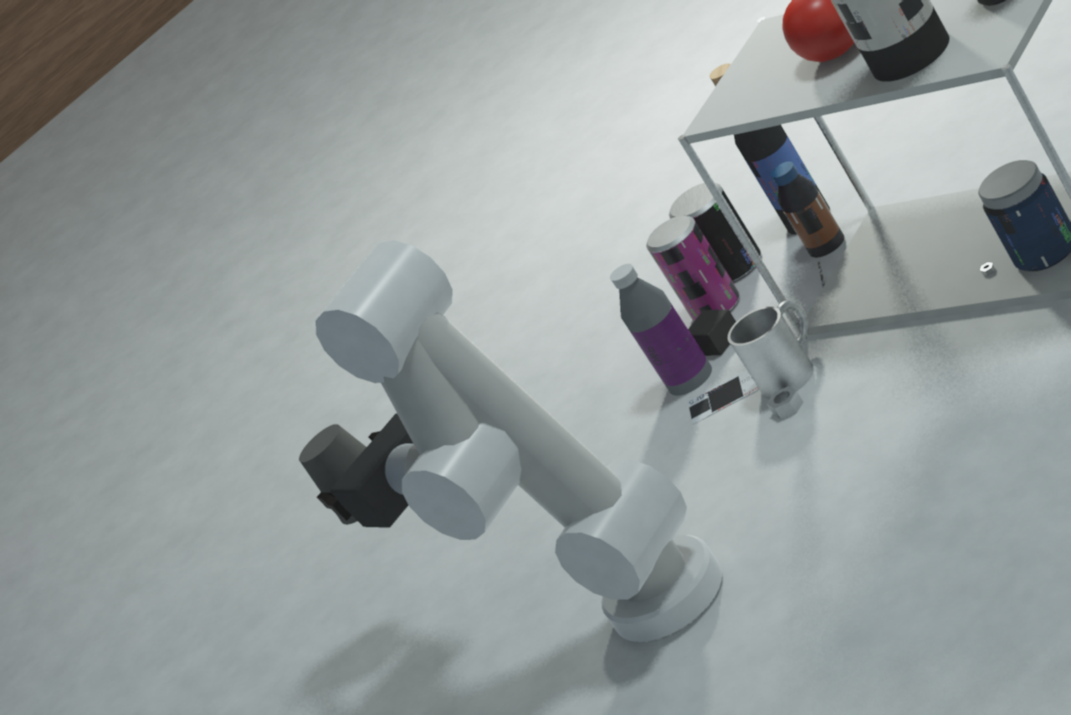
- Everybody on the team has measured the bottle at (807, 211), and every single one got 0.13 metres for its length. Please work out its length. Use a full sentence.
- The overall length of the bottle at (807, 211) works out to 0.13 metres.
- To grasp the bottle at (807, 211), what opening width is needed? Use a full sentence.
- The bottle at (807, 211) has a width of 0.05 metres.
